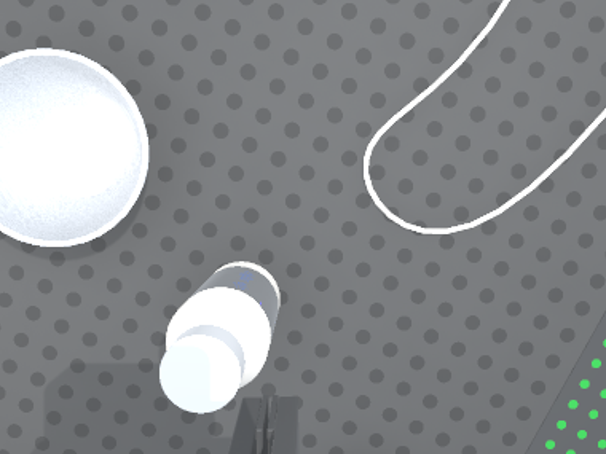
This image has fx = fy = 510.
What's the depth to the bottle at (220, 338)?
18.9 centimetres.

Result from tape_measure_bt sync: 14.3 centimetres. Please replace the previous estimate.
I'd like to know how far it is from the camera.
14.3 centimetres.

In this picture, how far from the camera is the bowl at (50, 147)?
21.7 centimetres.

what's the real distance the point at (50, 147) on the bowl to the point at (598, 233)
23.8 centimetres.

